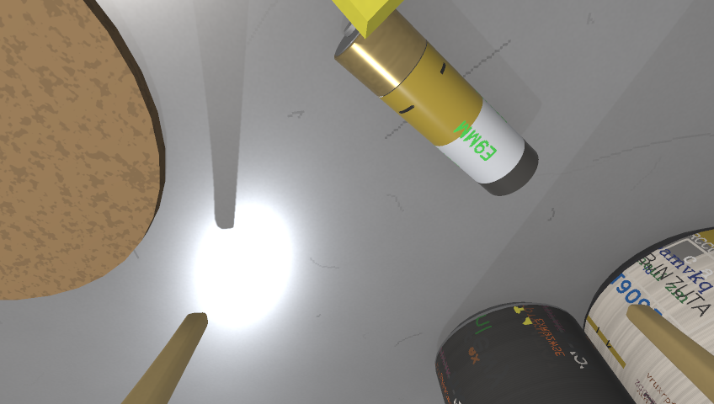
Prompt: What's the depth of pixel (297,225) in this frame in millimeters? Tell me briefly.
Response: Roughly 103 millimetres.

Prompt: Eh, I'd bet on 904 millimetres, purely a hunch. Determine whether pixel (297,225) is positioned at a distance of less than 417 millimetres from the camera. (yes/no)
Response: yes

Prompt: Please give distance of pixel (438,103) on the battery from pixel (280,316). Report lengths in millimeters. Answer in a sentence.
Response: It's about 85 millimetres.

